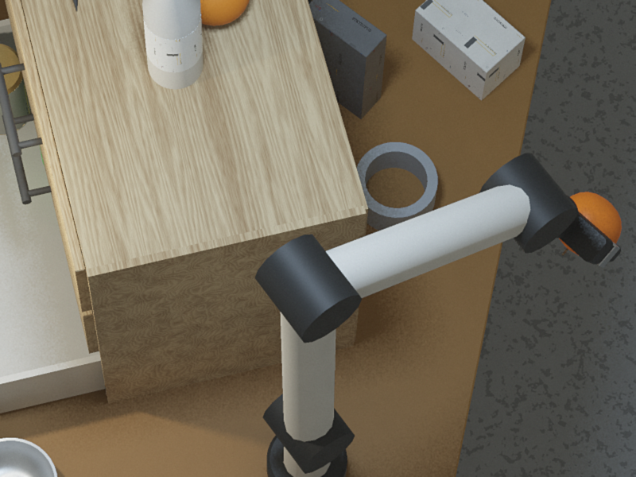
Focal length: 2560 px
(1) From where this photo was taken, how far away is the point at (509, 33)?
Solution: Close to 3.15 m.
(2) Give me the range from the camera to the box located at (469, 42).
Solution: About 3.15 m.
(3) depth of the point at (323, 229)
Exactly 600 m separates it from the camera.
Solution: It looks closer to 2.72 m, so I'd double-check that 600 m.
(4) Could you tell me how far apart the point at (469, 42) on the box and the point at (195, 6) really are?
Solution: About 0.6 m apart.
